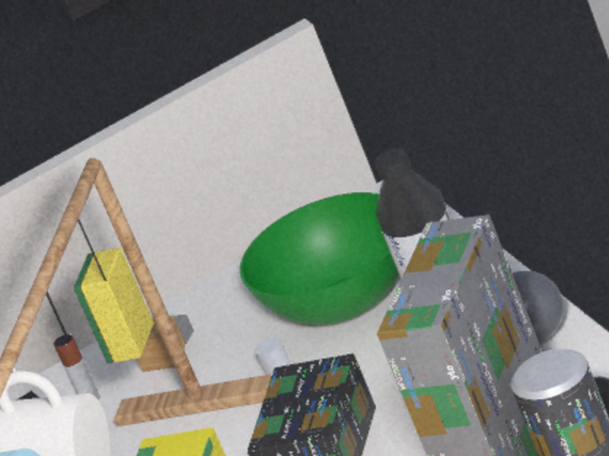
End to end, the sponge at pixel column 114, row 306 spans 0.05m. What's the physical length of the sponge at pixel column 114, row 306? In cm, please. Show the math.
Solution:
Physical span = 5.0 cm (your figure)
No estimate is needed, so the answer is 5.0 cm.
